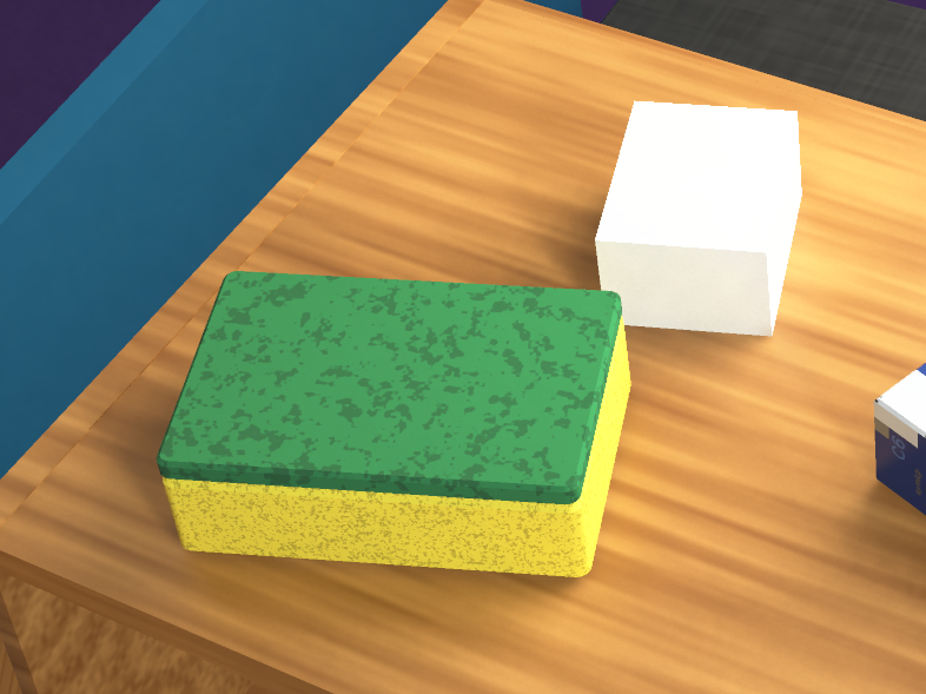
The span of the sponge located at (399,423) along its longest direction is 10.3 centimeters.
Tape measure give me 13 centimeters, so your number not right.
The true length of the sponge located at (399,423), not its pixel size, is 13 centimeters.
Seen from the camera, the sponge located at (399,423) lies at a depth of 79.9 centimeters.
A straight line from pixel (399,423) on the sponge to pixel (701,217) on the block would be 12.2 centimeters long.
